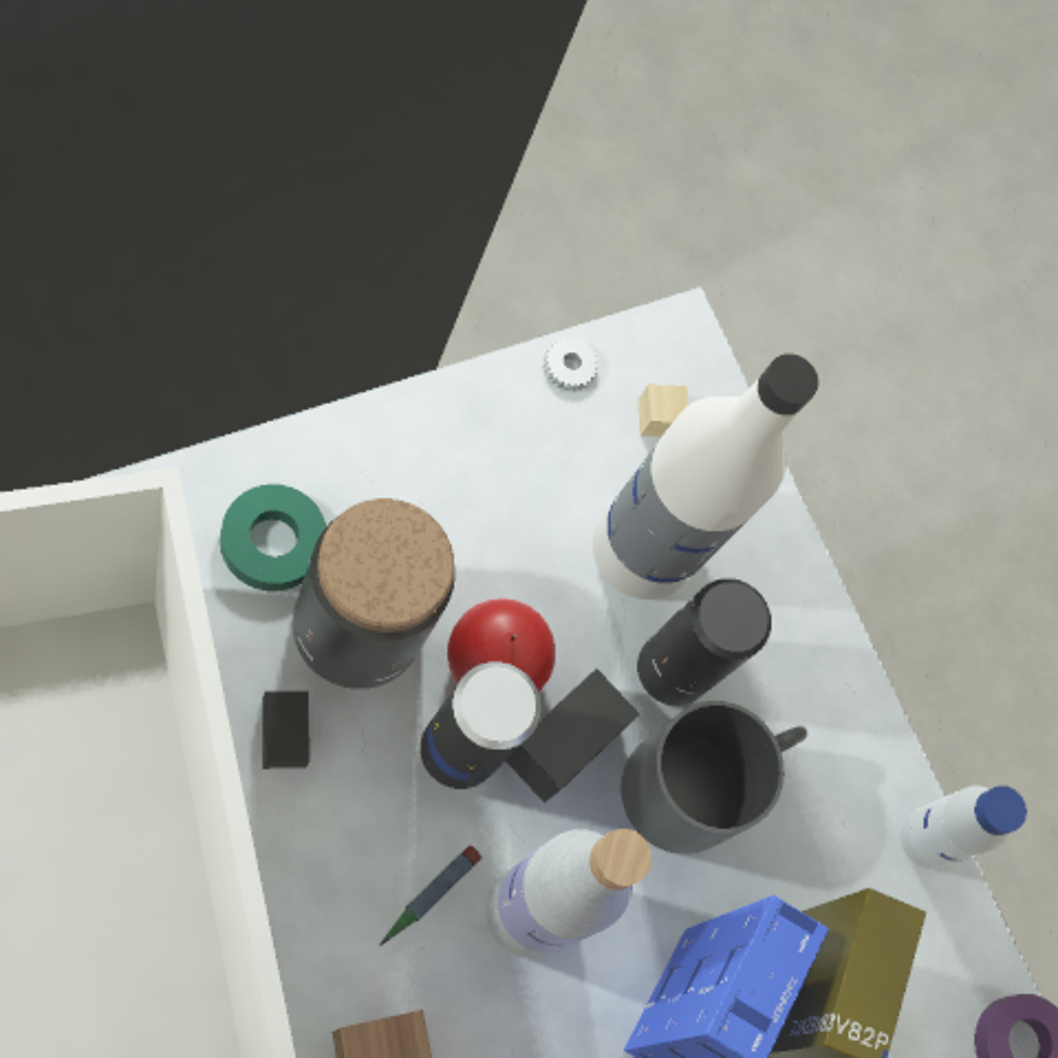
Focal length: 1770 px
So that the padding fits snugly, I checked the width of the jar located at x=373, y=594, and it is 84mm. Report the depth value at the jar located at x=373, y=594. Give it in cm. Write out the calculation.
Actual size = 8.4 cm (your figure)
Edges: (306, 571), (440, 616)
Size in pixels = √((440 - 306)² + (616 - 571)²) = 141 px
Distance from the camera = focal length · actual size / size in pixels = 1770 · 8.4 / 141 = 105.4 cm
